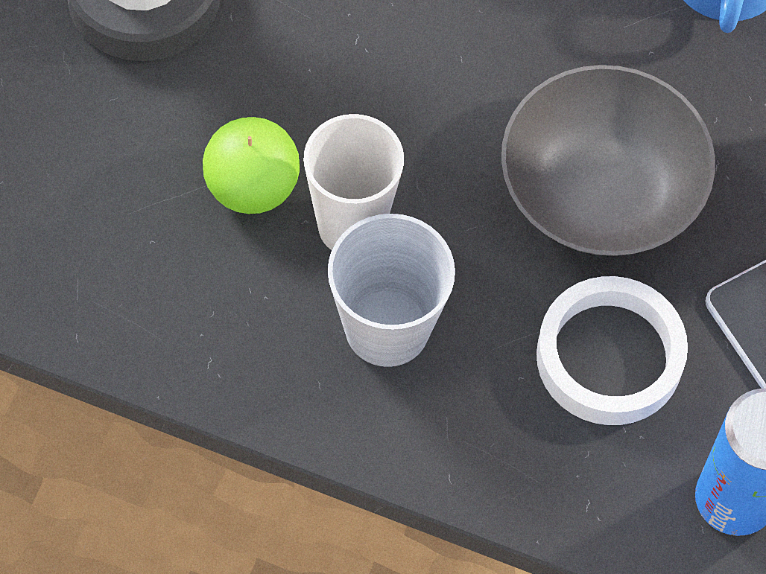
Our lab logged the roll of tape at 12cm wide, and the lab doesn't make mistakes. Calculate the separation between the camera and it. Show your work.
Physical span = 12.0 cm (your figure)
Edges: (541, 327), (681, 373)
Span in the image = √((681 − 541)² + (373 − 327)²) = 147 px
Focal length ≈ 2430 px
Depth = focal length × physical span ÷ span in the image = 2430 × 12.0 ÷ 147 = 198.4 cm
